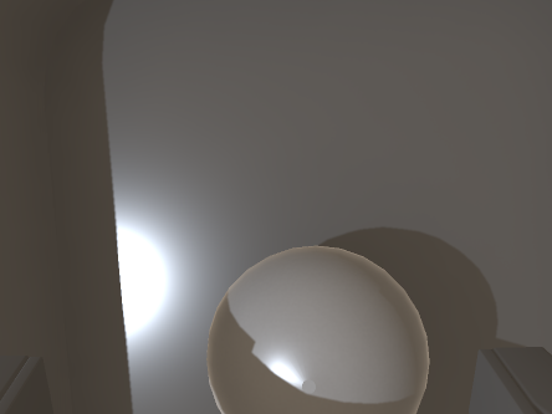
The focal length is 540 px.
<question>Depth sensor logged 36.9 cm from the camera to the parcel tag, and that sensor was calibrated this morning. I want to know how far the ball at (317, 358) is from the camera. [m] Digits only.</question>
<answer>0.113</answer>
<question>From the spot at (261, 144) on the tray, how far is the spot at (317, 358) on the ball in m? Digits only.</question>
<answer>0.08</answer>
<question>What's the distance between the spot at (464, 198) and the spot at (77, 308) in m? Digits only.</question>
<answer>0.129</answer>
